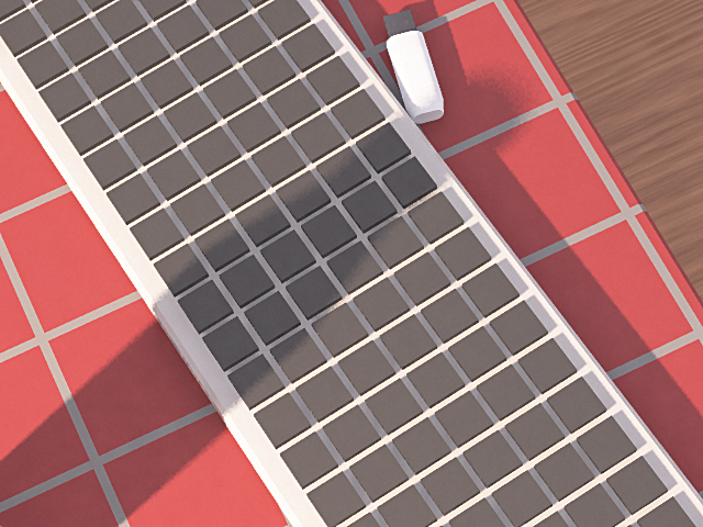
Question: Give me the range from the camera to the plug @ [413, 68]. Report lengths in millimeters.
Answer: 805

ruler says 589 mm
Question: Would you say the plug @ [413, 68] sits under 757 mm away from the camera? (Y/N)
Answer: Y

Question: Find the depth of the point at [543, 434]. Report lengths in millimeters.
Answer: 532

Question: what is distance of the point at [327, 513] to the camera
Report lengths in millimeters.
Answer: 527

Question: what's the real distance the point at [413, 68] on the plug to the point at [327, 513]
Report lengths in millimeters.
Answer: 143

